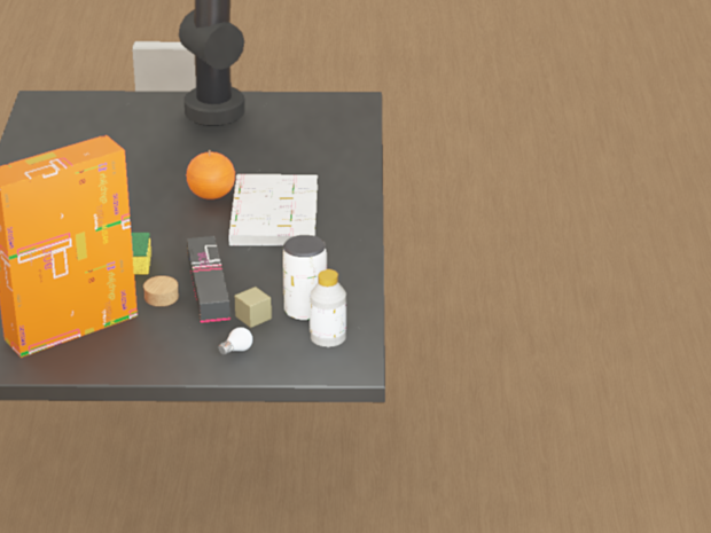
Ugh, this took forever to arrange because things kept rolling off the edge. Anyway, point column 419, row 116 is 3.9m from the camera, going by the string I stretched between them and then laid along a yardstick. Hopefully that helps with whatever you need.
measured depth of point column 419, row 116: 3.9m
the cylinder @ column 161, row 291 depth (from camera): 2.33m
